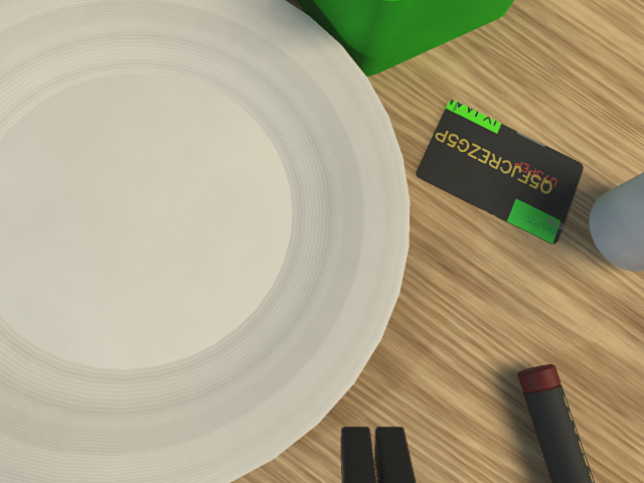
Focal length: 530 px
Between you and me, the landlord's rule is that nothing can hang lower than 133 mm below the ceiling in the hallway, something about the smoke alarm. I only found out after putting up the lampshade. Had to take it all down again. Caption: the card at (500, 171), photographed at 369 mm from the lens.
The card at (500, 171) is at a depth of 369 mm.
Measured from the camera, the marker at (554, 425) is 307 mm away.
